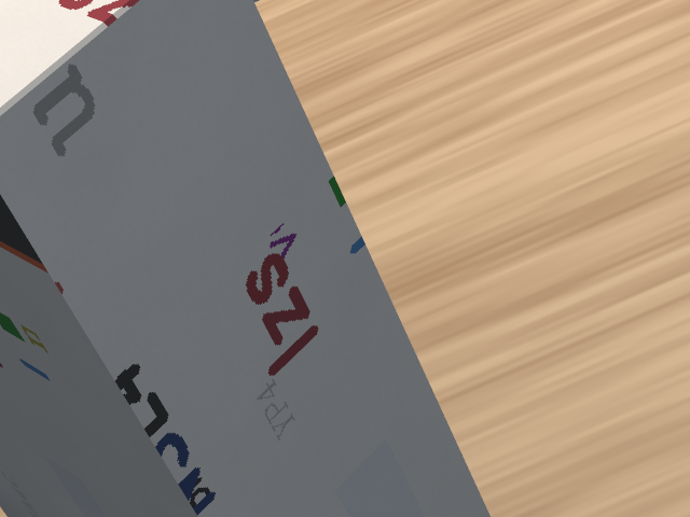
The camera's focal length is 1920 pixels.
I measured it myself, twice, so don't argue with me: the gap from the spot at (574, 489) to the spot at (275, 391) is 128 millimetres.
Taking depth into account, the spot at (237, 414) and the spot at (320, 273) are 32 millimetres apart.
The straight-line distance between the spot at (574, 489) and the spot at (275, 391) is 128 millimetres.
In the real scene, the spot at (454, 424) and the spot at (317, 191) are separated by 156 millimetres, point to point.
